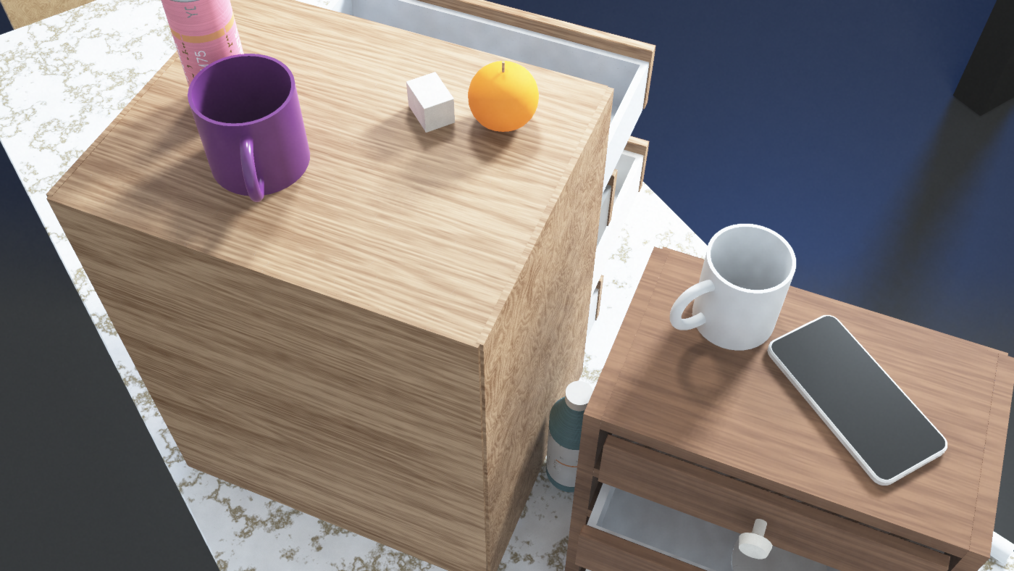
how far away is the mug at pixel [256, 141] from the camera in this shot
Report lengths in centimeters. 82 cm
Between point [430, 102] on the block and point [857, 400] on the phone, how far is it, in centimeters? 44.4 cm
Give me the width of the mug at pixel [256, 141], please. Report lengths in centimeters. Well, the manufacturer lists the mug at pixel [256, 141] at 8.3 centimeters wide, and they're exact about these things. 8.3 cm
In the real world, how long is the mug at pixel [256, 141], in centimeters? 11.9 cm
